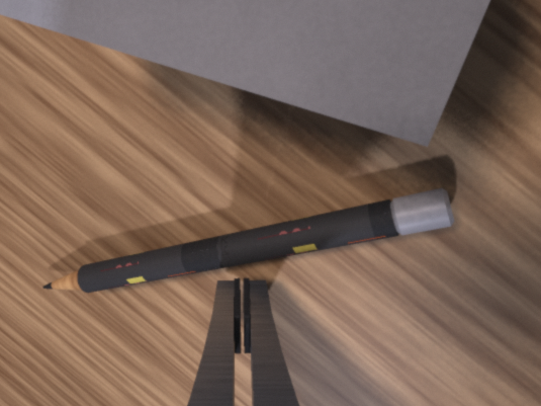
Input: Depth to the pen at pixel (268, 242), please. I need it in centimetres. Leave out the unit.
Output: 12.4
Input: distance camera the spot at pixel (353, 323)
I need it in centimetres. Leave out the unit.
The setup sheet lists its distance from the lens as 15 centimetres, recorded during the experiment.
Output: 15
